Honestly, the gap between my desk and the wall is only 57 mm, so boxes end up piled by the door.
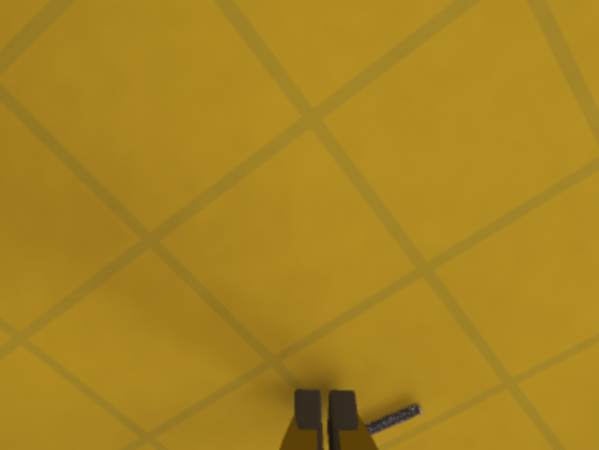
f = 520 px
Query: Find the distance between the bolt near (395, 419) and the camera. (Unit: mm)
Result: I'd say 158 mm.
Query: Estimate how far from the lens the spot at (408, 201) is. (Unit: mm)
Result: Depth: 130 mm.
